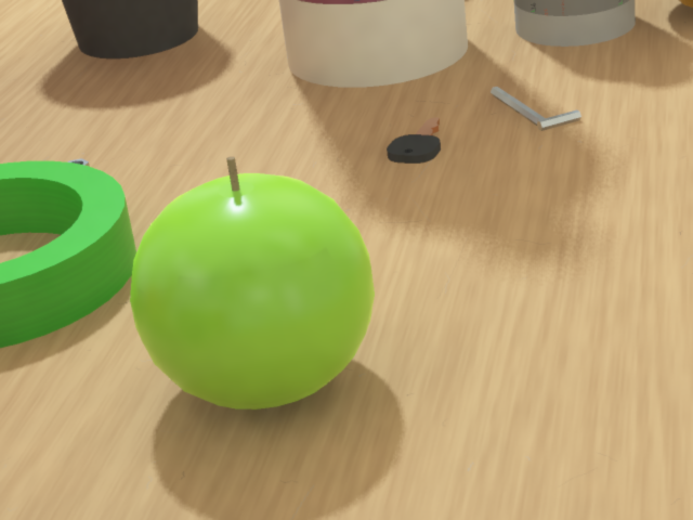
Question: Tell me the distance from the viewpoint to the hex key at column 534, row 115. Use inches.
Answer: 24.6

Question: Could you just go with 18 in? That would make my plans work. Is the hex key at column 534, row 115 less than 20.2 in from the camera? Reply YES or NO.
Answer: NO

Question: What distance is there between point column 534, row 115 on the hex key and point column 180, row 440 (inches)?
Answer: 9.7

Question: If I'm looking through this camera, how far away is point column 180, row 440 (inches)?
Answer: 17.7

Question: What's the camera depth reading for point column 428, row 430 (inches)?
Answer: 17.3

